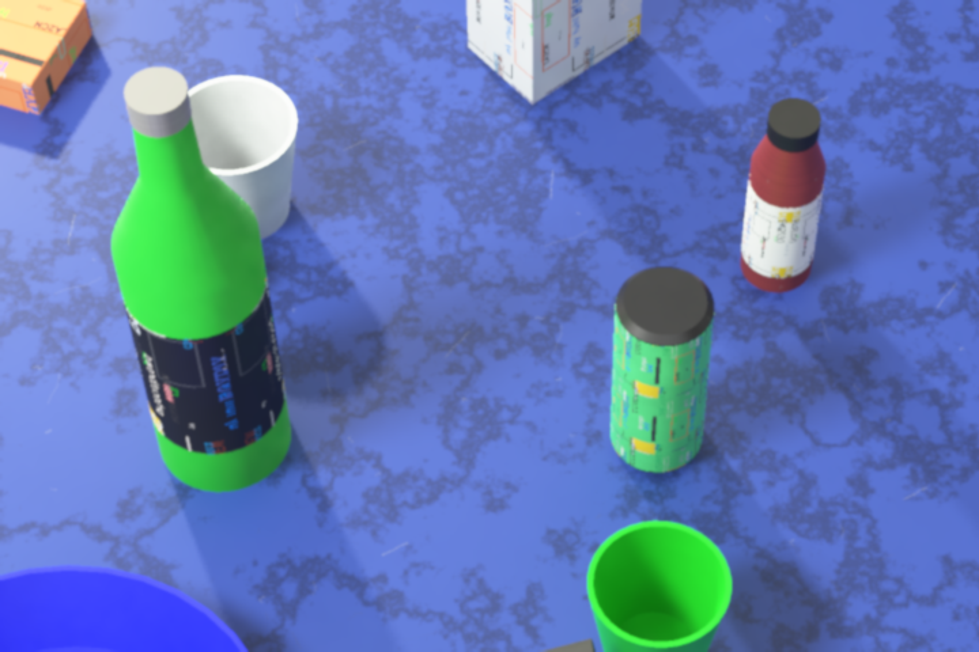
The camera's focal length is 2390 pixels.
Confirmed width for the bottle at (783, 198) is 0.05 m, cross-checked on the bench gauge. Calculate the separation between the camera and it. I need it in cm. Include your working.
Physical span ≈ 5.0 cm, as given
Endpoints: (748, 190), (820, 199)
Span in pixels = √((820 − 748)² + (199 − 190)²) = 73 px
Depth = focal length × physical span ÷ span in pixels = 2390 × 5.0 ÷ 73 = 163.7 cm
